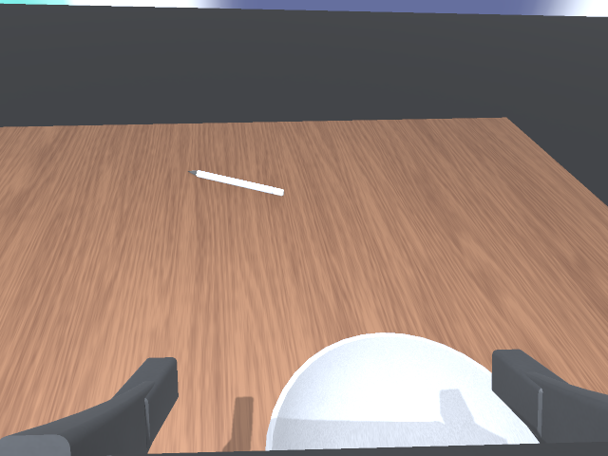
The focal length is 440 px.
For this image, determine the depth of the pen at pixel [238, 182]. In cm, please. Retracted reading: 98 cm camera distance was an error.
approx. 46.4 centimetres
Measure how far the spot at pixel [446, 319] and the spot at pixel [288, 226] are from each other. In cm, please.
approx. 16.6 centimetres
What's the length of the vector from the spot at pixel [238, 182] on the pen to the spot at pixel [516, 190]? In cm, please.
approx. 31 centimetres
